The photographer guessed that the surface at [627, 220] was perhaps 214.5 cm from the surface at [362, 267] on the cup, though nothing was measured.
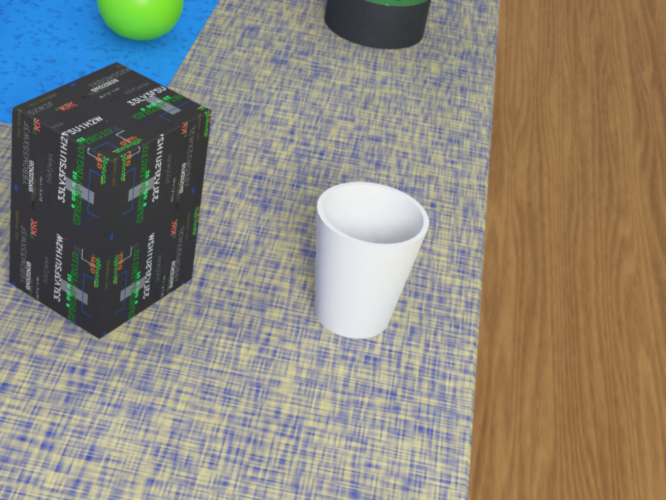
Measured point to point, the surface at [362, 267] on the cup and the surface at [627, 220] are 189.5 cm apart.
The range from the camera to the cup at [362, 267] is 73.9 cm.
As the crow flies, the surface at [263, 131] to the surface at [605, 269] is 154.7 cm.
